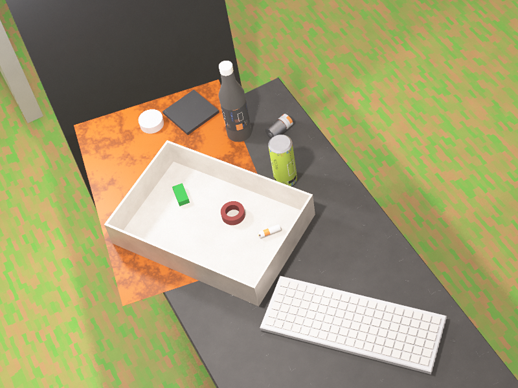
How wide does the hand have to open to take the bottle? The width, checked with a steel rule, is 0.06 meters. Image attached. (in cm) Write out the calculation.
Physical size = 6.0 cm (as stated)
Answer: 6.0 cm
